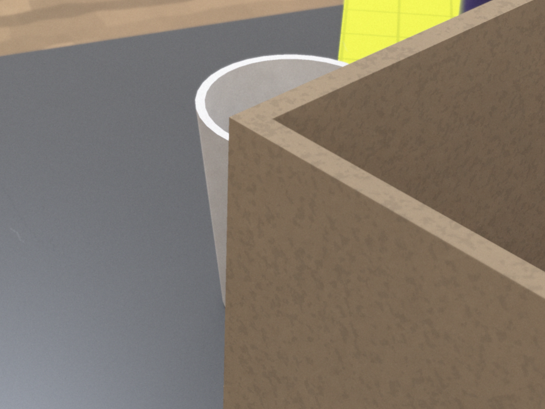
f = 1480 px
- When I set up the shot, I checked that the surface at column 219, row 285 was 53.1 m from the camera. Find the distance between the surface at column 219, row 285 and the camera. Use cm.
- Roughly 53.1 centimeters. The 53.1 m figure must have the wrong number or unit.
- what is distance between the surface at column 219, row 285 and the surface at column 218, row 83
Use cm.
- Roughly 7.9 centimeters.
